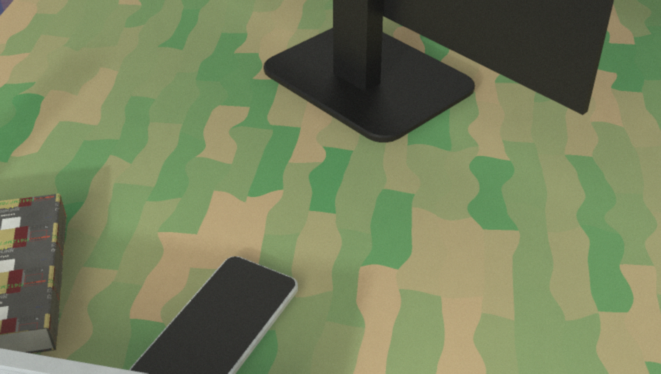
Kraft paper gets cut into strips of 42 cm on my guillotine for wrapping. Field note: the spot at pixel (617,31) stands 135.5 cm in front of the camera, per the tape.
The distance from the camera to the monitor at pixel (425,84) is 121.8 cm.
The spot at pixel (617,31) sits 135.5 cm from the camera.
